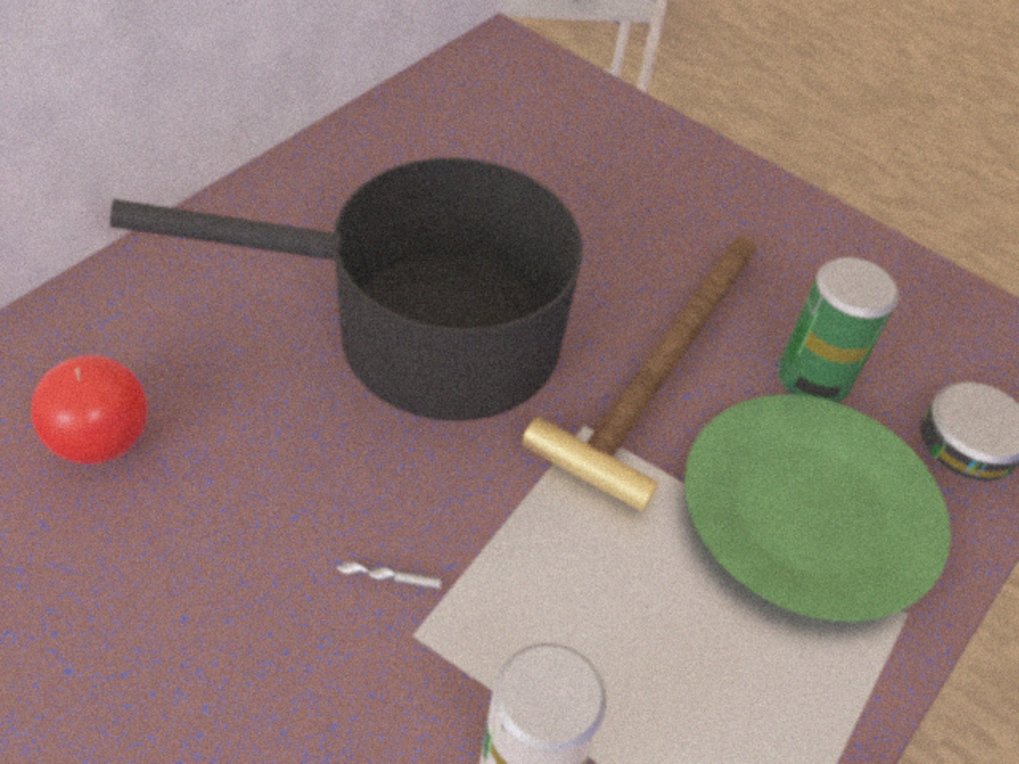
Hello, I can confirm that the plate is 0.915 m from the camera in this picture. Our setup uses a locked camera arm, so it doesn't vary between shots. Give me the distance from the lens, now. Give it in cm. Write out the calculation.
Depth ≈ 91.5 cm (your figure)
There's nothing to calculate: the depth is 91.5 cm.
